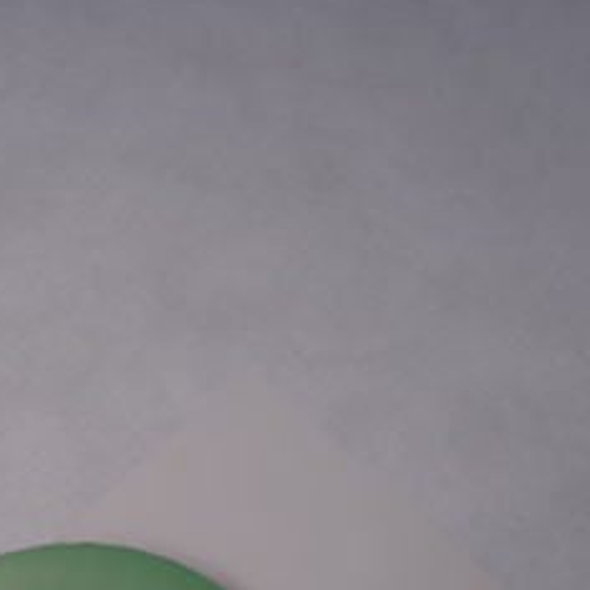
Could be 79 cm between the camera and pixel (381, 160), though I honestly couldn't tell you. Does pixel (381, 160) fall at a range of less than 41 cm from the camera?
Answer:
No
